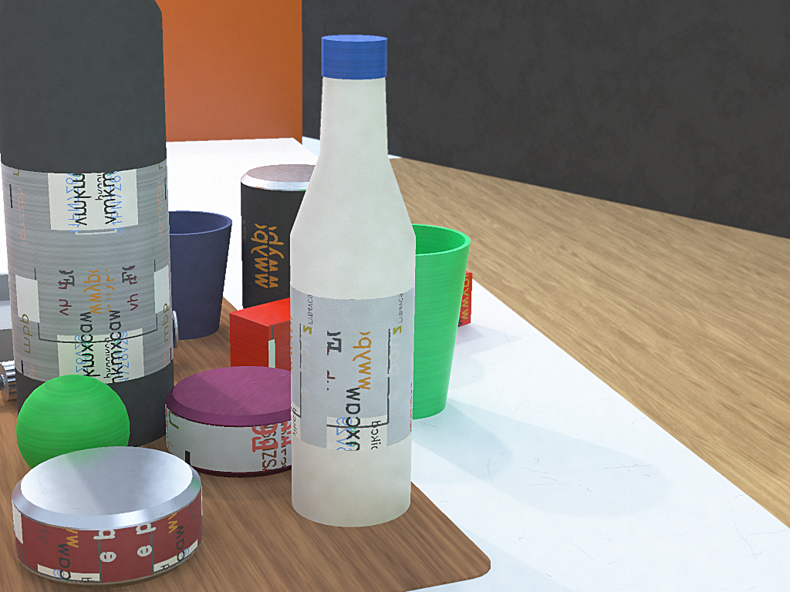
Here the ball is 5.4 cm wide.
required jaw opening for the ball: 5.4 cm
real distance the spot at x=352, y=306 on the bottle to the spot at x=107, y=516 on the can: 14.5 cm
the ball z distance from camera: 66.8 cm
